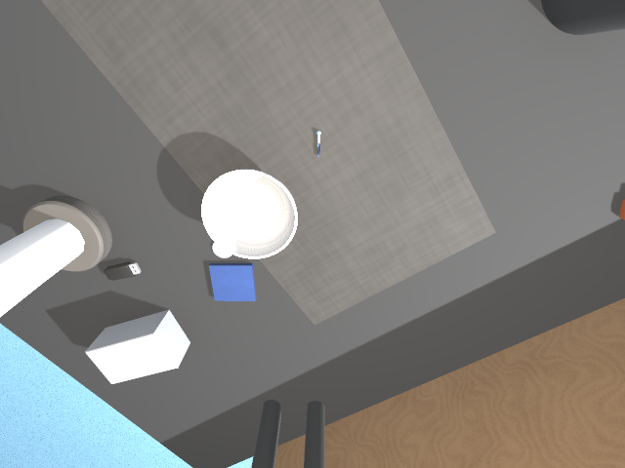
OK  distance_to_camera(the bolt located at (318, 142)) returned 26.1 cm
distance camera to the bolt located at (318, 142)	26.1 cm.
